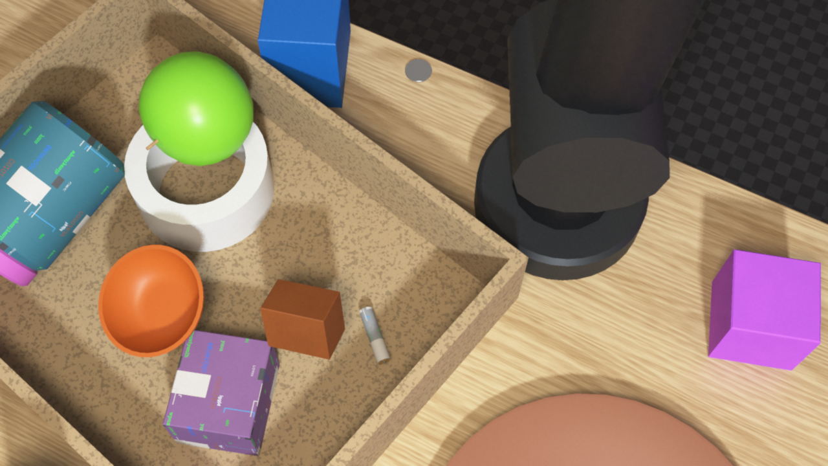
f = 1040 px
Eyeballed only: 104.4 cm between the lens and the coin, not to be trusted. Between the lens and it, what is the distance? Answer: 89.3 cm
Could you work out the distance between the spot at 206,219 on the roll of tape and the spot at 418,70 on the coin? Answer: 23.6 cm
